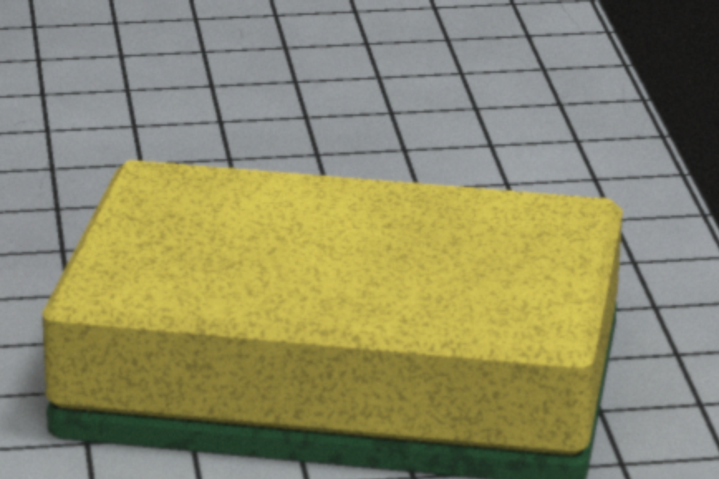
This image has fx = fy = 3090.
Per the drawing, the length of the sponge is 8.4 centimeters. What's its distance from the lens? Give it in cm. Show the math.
Real size = 8.4 cm (as stated)
Opposite edges: (52, 294), (610, 344)
Size in the image = √((610 - 52)² + (344 - 294)²) = 560 px
Depth = focal length × real size / size in the image = 3090 × 8.4 / 560 = 46.4 cm
